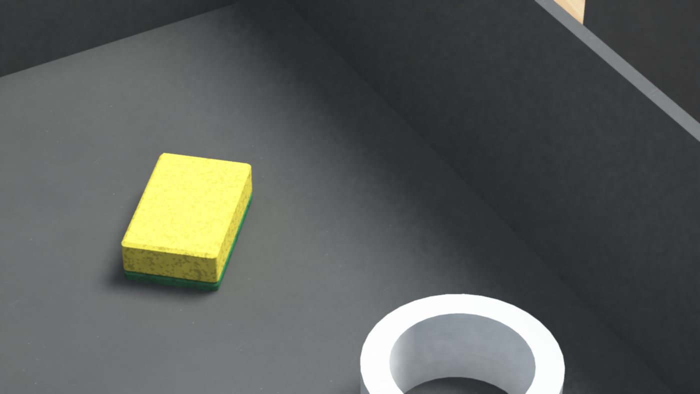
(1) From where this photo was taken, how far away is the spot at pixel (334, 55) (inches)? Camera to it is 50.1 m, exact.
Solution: Roughly 50.1 inches. The 50.1 m figure must have the wrong number or unit.
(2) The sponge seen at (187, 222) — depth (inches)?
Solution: 43.1 inches
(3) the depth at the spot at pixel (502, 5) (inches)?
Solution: 41.6 inches
